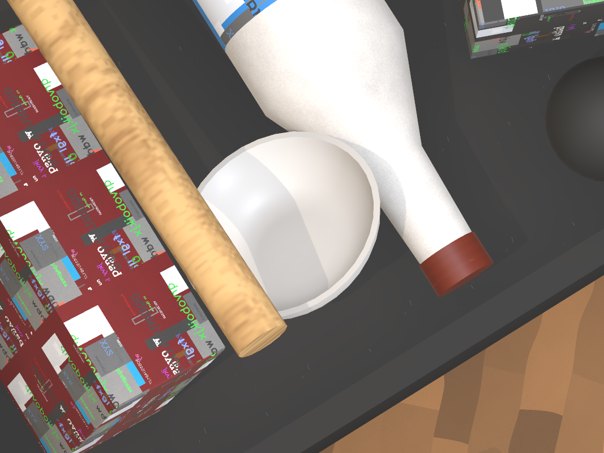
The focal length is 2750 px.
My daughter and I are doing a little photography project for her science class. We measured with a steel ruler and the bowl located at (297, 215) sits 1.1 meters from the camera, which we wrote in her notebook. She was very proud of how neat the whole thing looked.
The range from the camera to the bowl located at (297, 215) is 1.1 meters.
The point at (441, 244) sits 1.09 meters from the camera.
